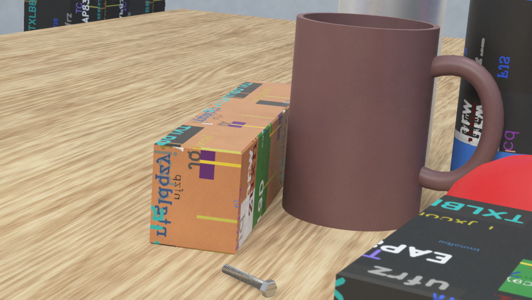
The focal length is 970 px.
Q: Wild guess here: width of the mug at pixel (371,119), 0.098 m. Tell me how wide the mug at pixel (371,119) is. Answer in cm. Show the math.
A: Distance ≈ 47.5 cm
Opposite edges: (289, 117), (502, 133)
Span in pixels = √((502 - 289)² + (133 - 117)²) = 214 px
Physical span = distance × span in pixels / focal length = 47.5 × 214 / 970 = 10.5 cm
